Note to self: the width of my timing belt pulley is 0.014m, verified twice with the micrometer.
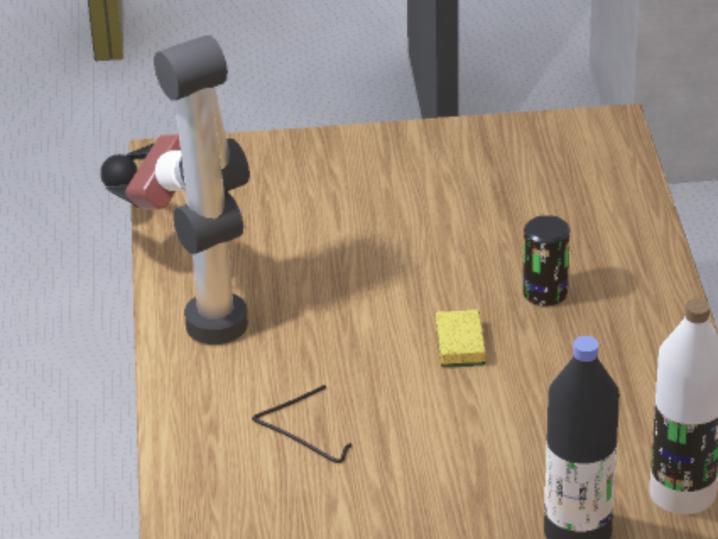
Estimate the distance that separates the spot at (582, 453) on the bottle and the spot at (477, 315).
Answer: Approximately 0.5m.
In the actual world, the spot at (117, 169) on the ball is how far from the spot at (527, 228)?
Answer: Just about 0.62m.
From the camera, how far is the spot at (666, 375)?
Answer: Somewhere near 2.91m.
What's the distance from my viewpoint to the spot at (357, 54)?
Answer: I'd say 5.18m.
